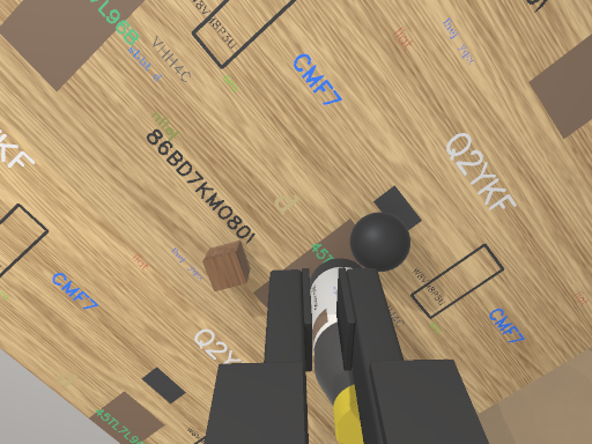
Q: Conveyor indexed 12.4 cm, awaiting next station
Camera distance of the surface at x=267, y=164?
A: 27.3 cm
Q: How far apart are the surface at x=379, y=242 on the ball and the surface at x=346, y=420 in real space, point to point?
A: 11 cm
